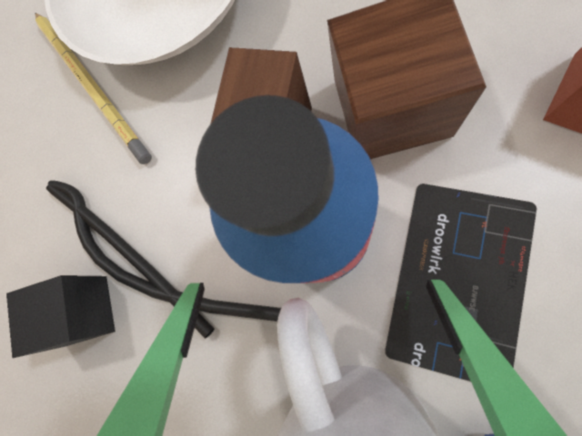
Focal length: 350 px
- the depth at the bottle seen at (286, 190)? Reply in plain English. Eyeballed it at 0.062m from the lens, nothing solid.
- Roughly 0.073m.
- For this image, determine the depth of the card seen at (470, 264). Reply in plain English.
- I'd estimate 0.163m.
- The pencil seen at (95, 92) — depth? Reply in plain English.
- Around 0.214m.
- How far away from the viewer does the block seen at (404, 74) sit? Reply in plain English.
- Somewhere near 0.135m.
